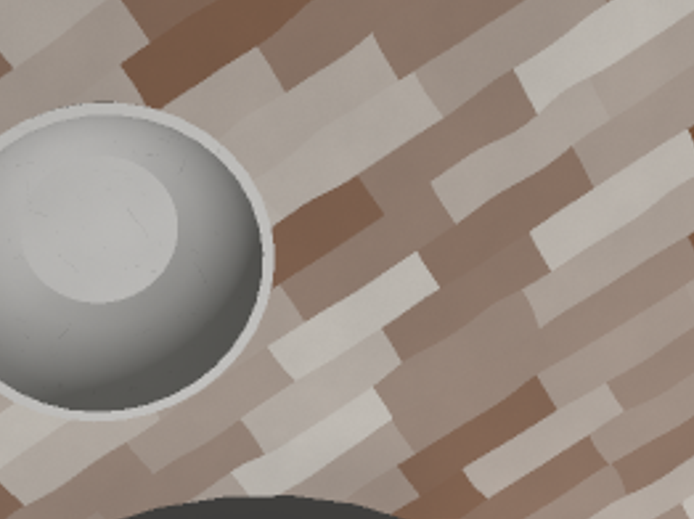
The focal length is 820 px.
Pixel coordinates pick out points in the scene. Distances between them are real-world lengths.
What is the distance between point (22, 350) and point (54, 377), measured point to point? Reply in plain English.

I'd say 1.2 cm.

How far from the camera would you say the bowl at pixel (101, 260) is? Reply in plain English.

Roughly 23.2 cm.

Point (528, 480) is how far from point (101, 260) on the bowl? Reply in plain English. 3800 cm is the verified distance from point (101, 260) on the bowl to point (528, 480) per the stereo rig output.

About 17.4 cm, going by the photo. Is 3800 cm a typo?

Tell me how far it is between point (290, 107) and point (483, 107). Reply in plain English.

About 5.8 cm.

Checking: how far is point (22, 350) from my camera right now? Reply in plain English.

It's 21.8 cm away.

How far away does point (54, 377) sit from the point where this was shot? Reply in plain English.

The depth is 22 cm.

